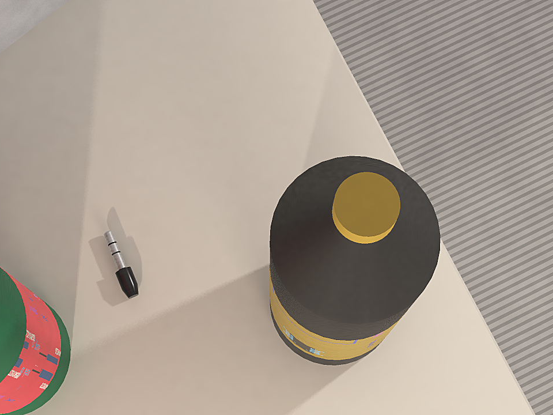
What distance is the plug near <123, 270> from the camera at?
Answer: About 83.3 centimetres.
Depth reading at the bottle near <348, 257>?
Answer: About 56.5 centimetres.
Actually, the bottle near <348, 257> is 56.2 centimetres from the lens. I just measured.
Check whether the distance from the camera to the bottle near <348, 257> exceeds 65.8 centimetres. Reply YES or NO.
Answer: NO.
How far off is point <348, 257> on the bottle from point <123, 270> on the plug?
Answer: About 30.2 centimetres.
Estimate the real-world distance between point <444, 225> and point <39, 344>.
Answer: About 102.3 centimetres.
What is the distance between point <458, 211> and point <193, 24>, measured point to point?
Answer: About 86.1 centimetres.
